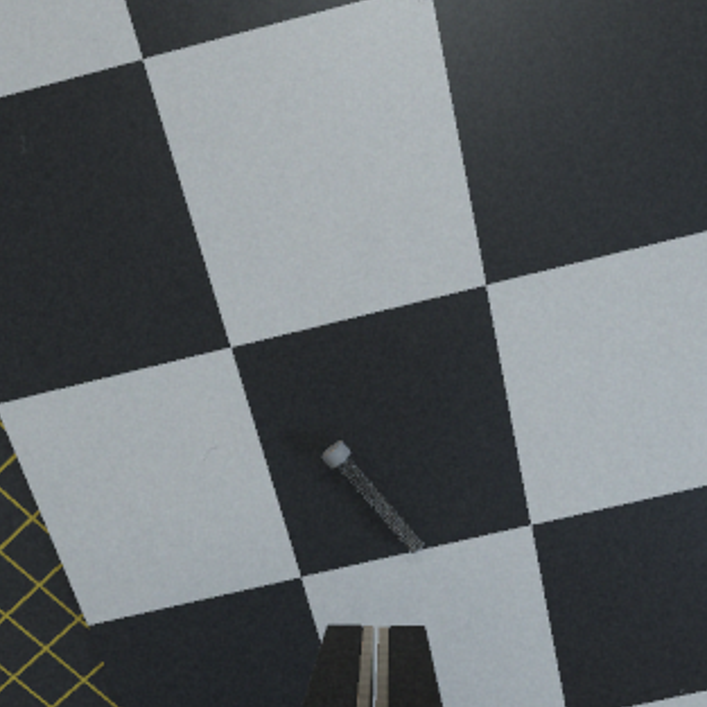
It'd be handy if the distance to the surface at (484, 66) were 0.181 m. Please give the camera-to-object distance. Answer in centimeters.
14 cm.
